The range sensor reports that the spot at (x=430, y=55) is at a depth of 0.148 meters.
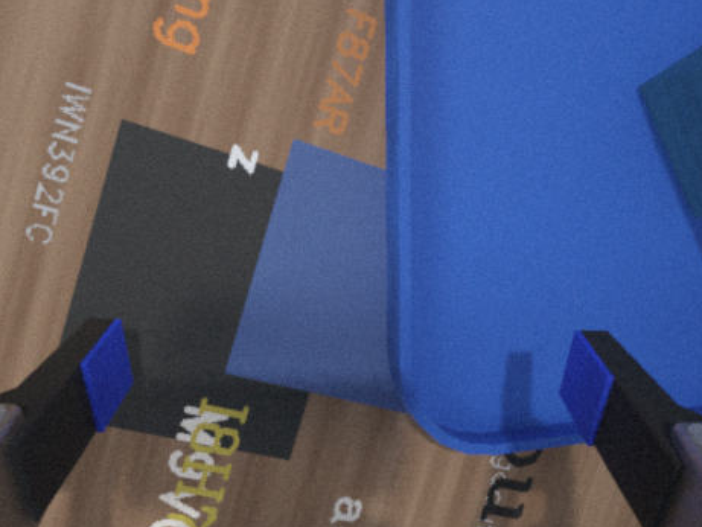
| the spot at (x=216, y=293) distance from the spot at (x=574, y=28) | 0.132 meters. |
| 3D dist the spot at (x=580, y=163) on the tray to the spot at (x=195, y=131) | 0.116 meters. |
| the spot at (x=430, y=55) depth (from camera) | 0.148 meters. |
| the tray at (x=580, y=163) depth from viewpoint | 0.163 meters. |
